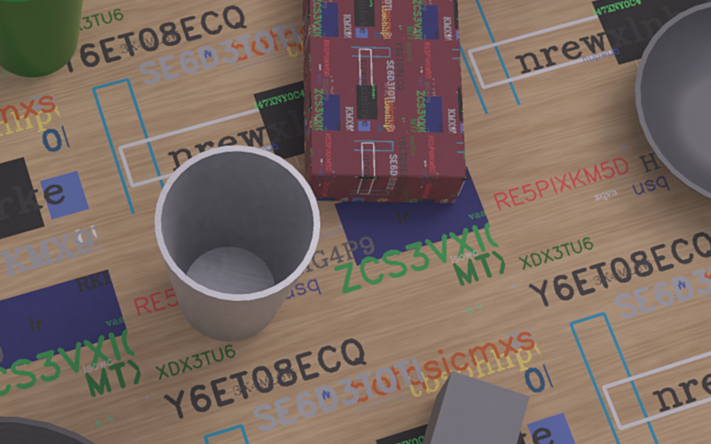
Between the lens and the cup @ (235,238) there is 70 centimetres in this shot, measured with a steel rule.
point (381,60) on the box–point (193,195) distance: 11 centimetres.
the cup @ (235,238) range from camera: 70 centimetres.
